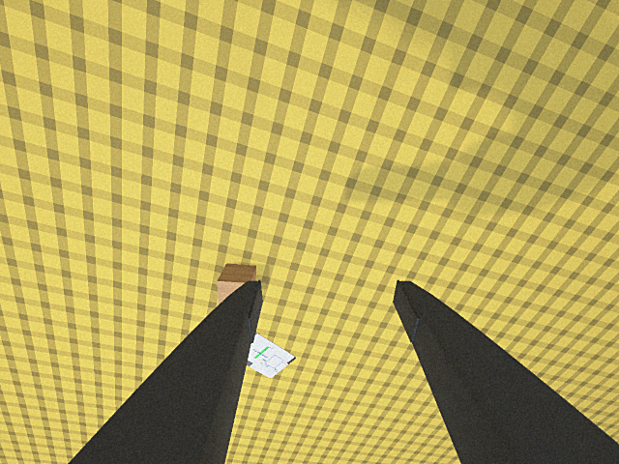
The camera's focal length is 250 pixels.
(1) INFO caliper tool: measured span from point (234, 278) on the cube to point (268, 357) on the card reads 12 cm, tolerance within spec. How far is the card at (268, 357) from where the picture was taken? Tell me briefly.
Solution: It's 26.9 cm away.
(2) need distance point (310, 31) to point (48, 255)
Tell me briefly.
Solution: I get 27 cm.
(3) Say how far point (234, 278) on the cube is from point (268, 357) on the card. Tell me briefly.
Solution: Based on your figure, 12 cm.
